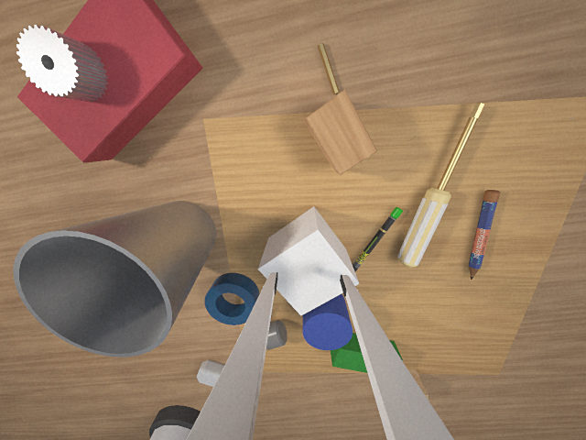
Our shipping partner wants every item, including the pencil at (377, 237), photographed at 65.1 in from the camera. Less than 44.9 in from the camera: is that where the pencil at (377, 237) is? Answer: yes
